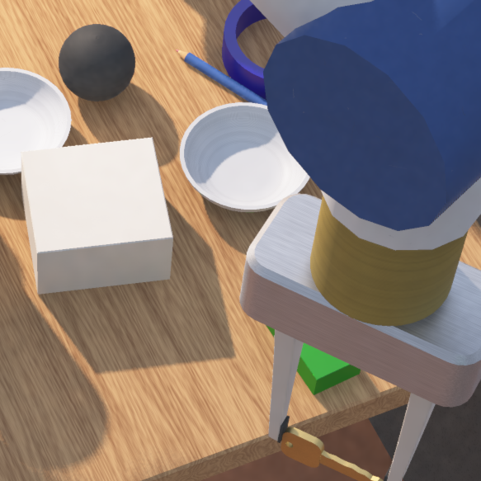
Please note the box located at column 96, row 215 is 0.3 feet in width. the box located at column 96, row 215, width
0.3 feet

